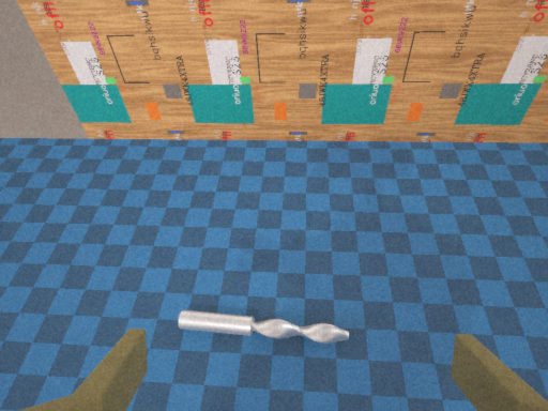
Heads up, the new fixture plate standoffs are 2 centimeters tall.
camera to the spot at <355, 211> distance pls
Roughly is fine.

around 29 centimeters

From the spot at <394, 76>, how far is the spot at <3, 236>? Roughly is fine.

around 60 centimeters

